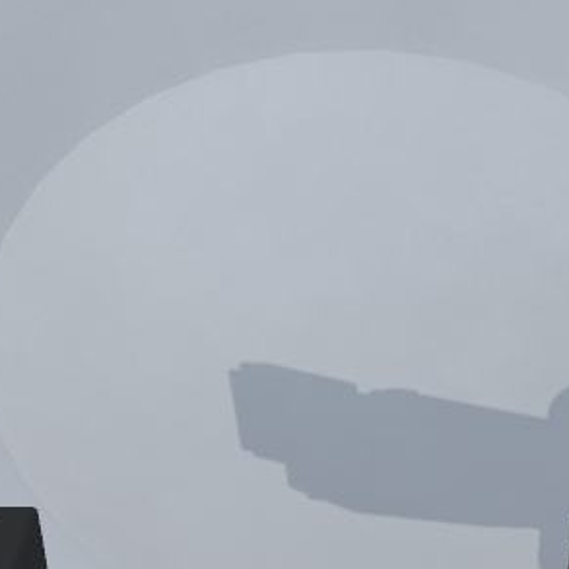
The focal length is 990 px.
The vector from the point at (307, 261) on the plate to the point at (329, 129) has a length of 0.9 inches.
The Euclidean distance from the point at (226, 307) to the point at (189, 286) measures 0.3 inches.
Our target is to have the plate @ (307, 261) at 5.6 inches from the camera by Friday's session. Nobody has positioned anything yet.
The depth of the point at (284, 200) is 5.6 inches.
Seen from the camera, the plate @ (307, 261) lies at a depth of 5.8 inches.
